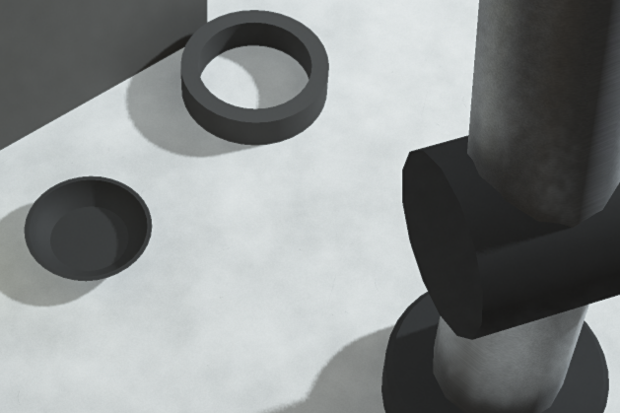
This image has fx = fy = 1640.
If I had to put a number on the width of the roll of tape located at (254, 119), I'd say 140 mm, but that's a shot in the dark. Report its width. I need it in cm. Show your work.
Depth ≈ 108.5 cm
Edge pixels: (181, 77), (327, 77)
Size in the image = 327 - 181 = 146 px
Physical size = depth × size in the image / focal length = 108.5 × 146 / 1640 = 9.7 cm
